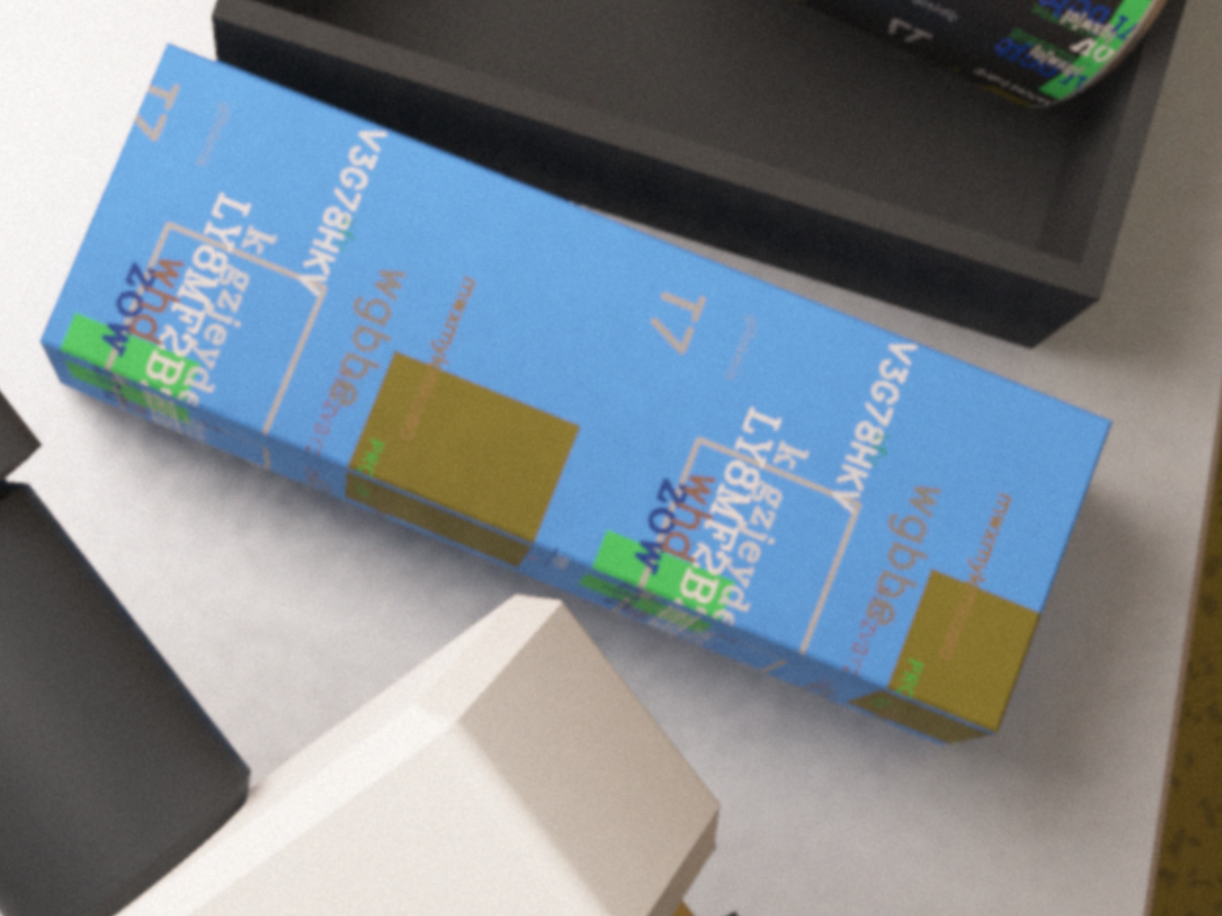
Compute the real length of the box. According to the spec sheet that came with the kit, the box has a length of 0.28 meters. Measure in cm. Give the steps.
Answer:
True size: about 28.0 cm (your figure)
So the length is 28.0 cm.
